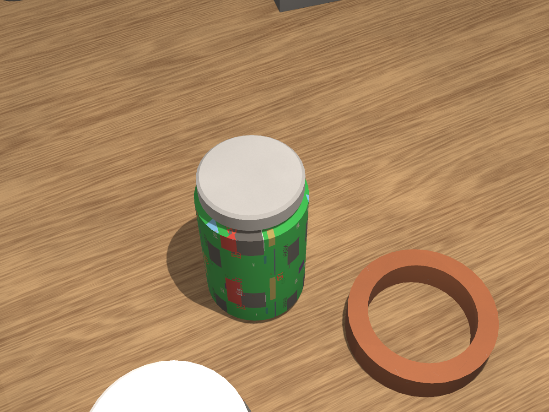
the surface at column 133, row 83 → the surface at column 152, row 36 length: 0.07 metres
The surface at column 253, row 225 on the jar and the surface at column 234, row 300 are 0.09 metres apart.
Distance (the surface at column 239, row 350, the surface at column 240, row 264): 0.08 metres
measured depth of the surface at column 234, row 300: 0.48 metres
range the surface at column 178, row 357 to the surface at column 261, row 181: 0.15 metres
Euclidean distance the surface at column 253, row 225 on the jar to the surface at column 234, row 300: 0.09 metres
